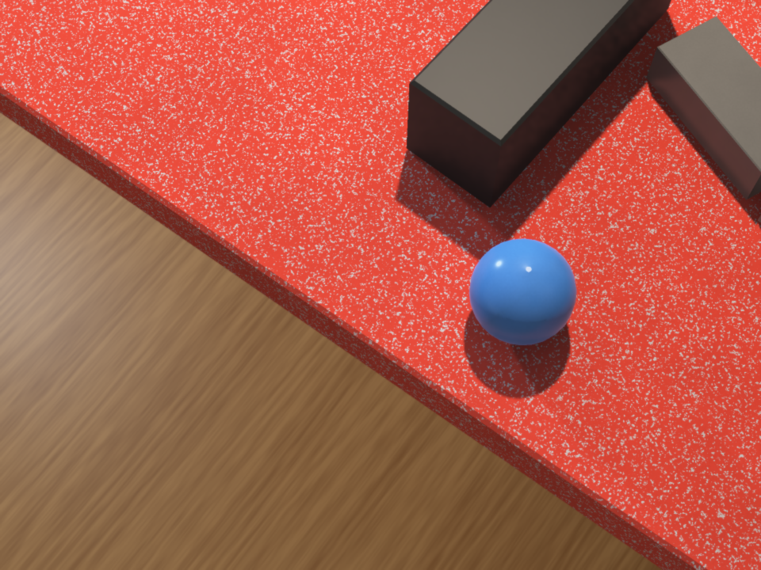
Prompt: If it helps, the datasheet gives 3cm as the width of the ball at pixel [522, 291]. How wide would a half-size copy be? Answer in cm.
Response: 1.5 cm

